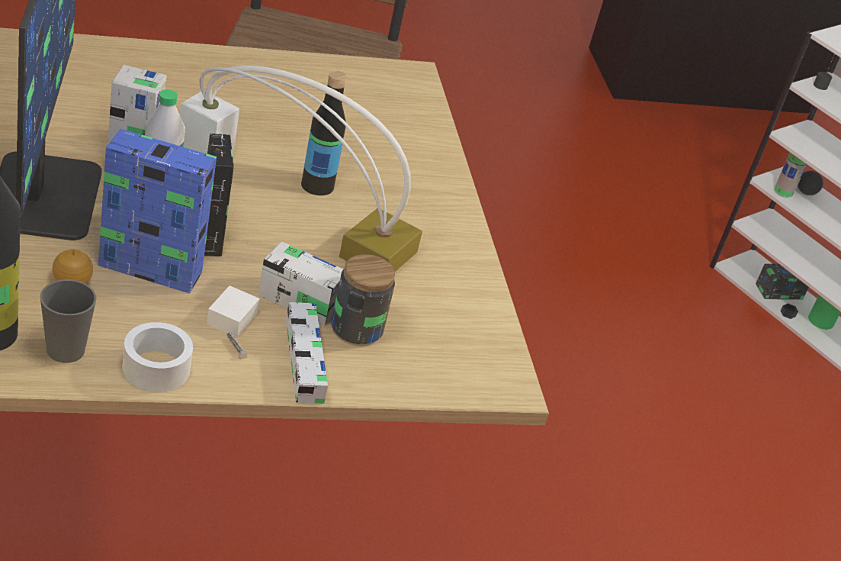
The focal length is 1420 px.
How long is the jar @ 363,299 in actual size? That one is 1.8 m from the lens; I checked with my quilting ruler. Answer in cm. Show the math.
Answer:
Depth ≈ 180.0 cm (from the question)
Opposite edges: (352, 343), (373, 256)
Size in pixels = √((373 − 352)² + (343 − 256)²) = 89 px
True size = depth × size in pixels / focal length = 180.0 × 89 / 1420 = 11.3 cm
